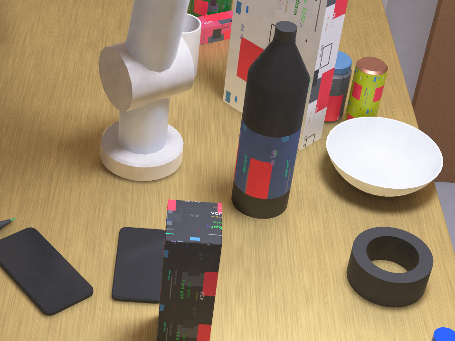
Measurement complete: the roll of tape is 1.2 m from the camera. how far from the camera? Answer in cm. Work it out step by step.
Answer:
Distance = 120.0 cm (your figure)
So the depth is 120.0 cm.
